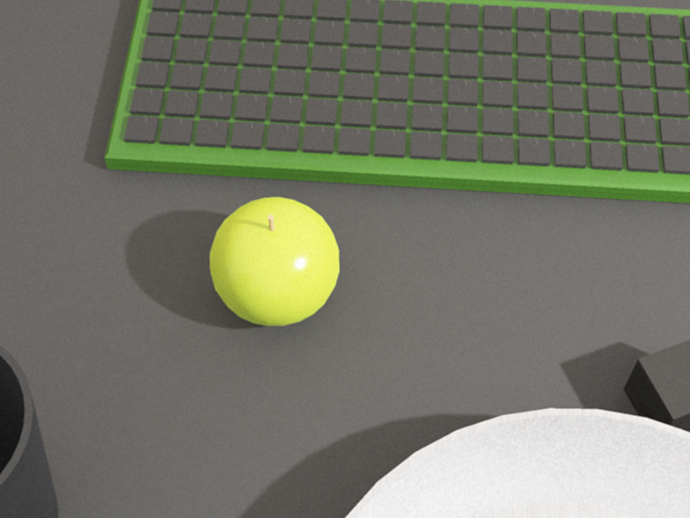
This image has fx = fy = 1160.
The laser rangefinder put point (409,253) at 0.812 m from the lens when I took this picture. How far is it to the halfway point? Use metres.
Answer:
0.406
